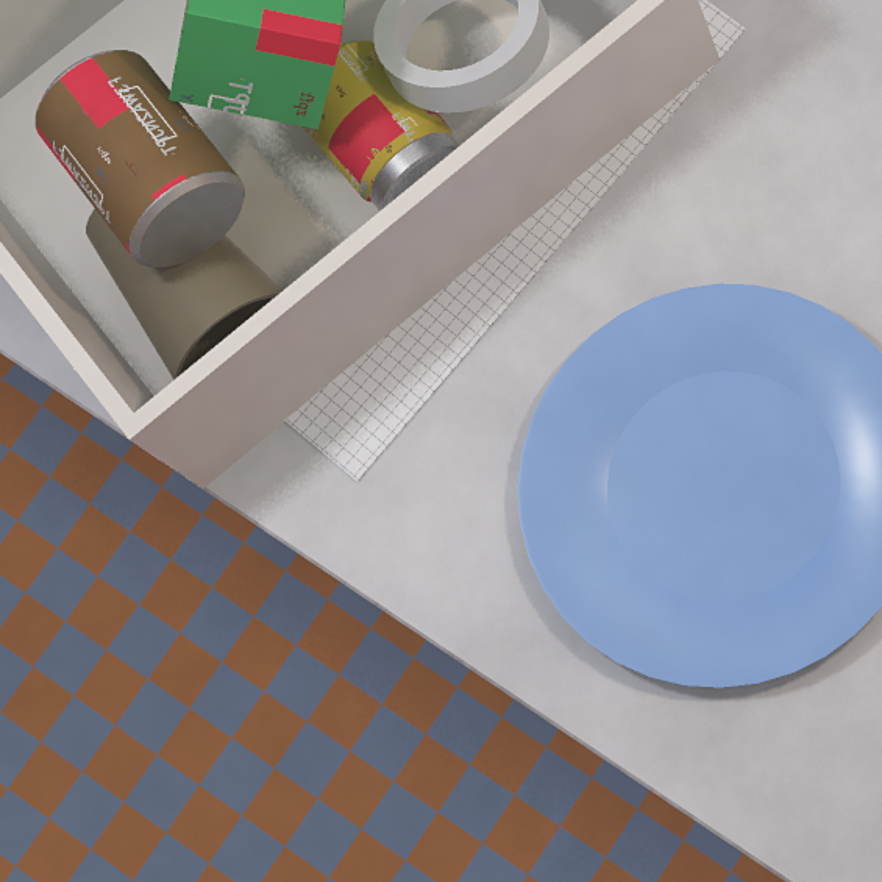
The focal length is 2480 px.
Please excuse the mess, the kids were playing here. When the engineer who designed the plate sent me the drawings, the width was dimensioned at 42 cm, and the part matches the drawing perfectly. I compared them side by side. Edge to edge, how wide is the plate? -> 42 cm.
